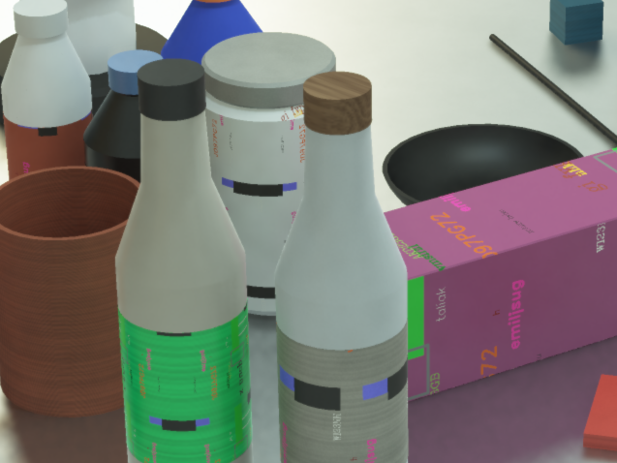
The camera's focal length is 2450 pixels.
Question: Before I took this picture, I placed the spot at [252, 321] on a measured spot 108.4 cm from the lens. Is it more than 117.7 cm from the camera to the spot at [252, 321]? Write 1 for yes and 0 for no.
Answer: 0

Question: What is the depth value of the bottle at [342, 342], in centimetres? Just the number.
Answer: 87.7

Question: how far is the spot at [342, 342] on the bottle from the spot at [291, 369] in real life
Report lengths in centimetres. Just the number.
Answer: 2.6

